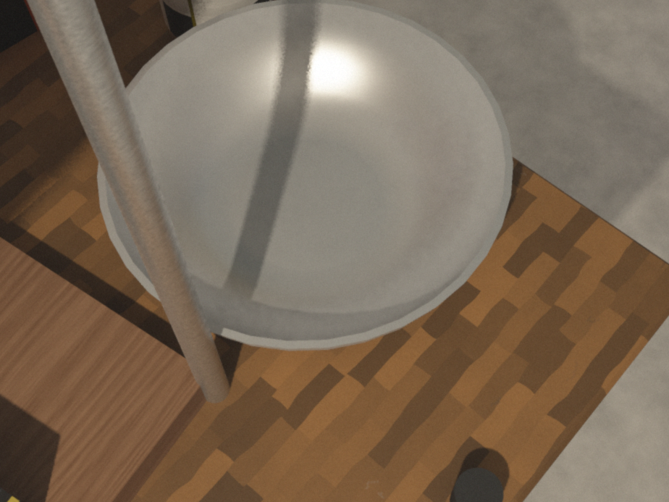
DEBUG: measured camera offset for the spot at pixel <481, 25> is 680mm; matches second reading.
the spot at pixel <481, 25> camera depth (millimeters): 680
